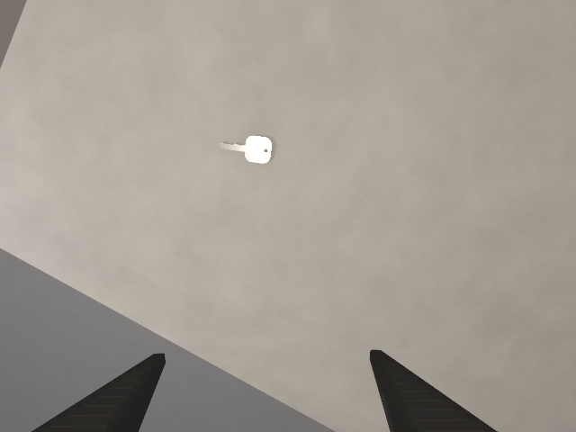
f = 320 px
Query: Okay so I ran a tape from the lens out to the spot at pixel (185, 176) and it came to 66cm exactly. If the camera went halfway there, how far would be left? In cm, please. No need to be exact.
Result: 33cm
